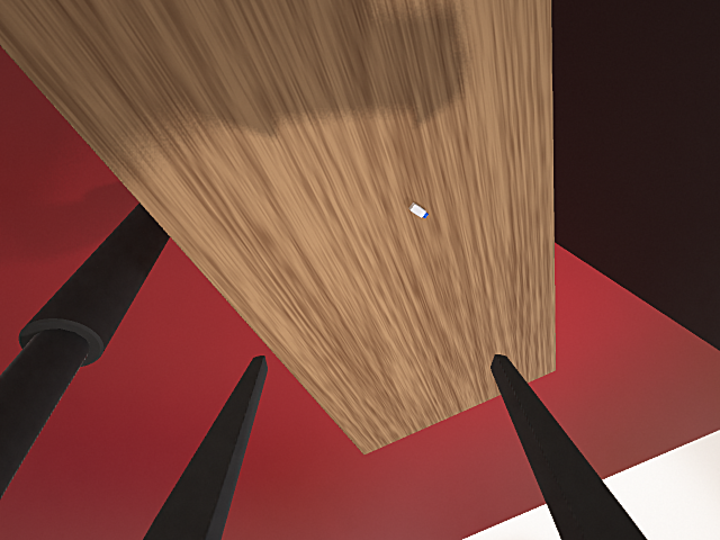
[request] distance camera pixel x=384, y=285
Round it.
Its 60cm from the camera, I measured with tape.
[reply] 60cm.
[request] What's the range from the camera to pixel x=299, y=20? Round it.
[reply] Roughly 36cm.
